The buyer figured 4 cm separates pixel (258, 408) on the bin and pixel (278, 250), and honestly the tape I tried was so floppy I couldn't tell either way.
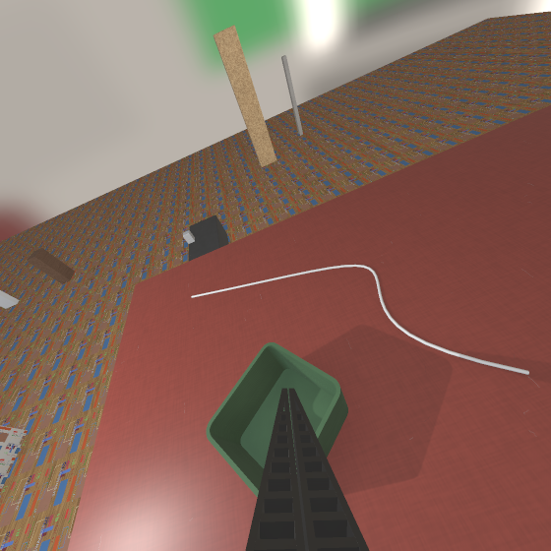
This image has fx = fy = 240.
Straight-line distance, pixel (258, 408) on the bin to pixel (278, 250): 25 cm.
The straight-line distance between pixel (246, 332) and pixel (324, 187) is 198 cm.
